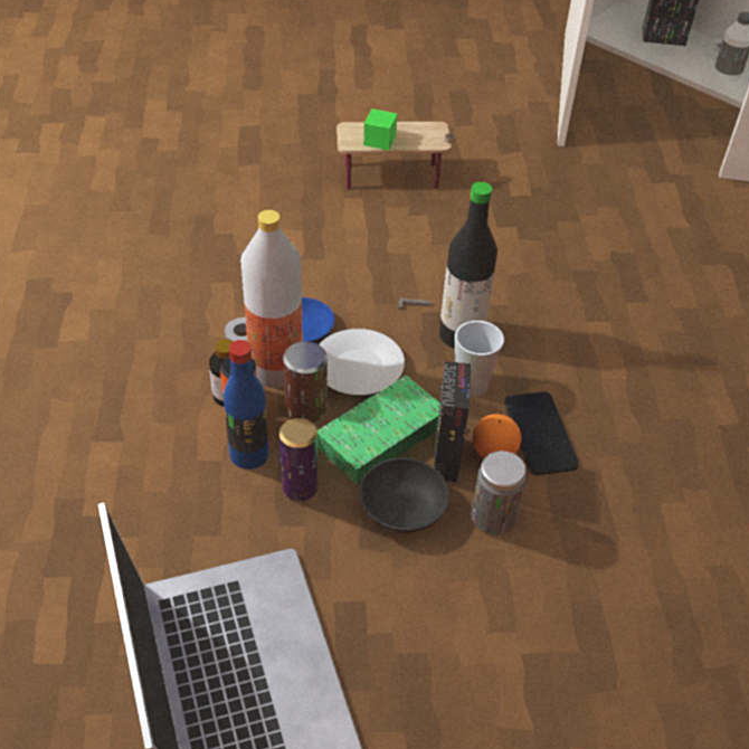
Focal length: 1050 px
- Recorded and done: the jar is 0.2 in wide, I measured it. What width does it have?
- It looks closer to 0.2 feet, so I'd double-check that 0.2 in.
